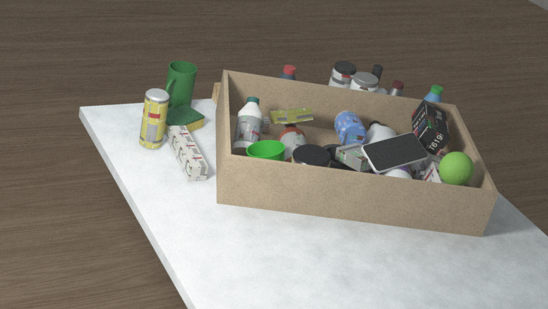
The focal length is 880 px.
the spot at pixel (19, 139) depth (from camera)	3.17 meters
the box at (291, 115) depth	2.04 meters
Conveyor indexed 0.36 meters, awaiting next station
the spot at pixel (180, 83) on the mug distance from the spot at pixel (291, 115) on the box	0.29 meters
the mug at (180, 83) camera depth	2.11 meters
